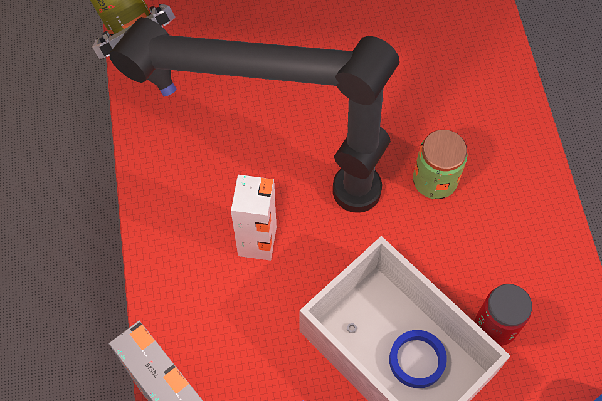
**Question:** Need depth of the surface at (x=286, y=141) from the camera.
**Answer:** 1.81 m

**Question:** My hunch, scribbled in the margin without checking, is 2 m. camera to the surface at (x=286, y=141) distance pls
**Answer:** 1.81 m

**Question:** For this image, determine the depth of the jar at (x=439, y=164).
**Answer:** 1.64 m

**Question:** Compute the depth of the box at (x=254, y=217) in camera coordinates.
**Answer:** 1.52 m

